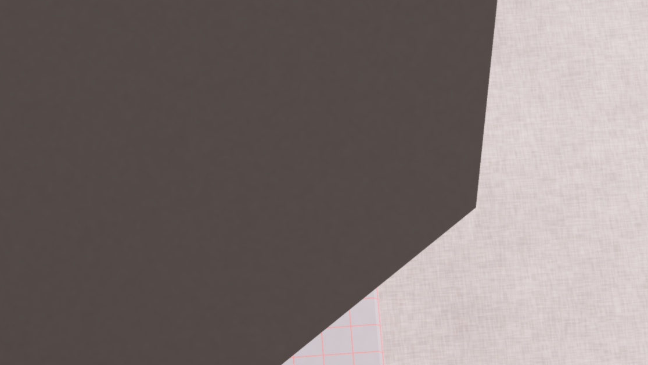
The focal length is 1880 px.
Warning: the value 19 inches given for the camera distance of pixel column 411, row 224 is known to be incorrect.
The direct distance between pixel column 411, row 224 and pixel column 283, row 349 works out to 2 inches.
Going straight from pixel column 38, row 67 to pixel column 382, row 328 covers 45 inches.
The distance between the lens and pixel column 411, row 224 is 24 inches.
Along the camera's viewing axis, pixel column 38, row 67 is 16 inches out.
